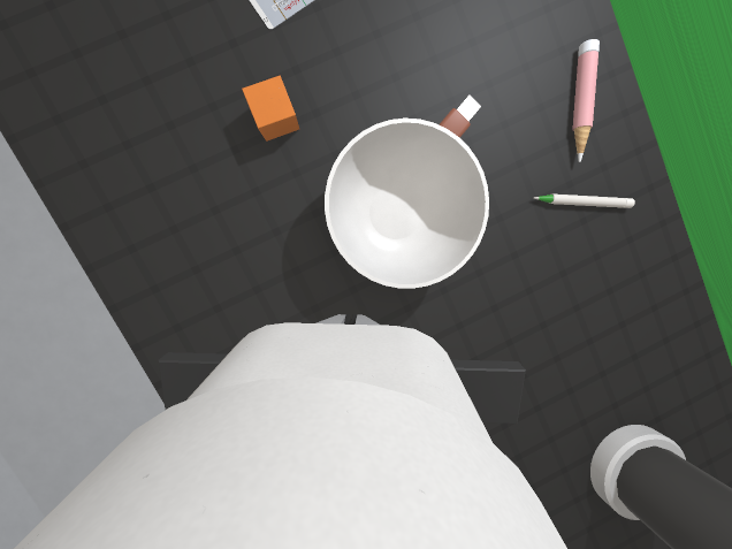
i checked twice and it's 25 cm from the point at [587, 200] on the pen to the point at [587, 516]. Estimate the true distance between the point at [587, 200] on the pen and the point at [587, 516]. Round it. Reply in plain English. The distance from the point at [587, 200] on the pen to the point at [587, 516] is 25 cm.
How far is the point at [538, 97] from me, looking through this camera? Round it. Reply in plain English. The scene depth at the point at [538, 97] is 22 cm.
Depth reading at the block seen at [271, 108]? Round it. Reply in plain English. The z-distance from the camera to the block seen at [271, 108] is 18 cm.
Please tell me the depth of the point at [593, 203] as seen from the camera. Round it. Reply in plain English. Seen from the camera, the point at [593, 203] lies at a depth of 22 cm.
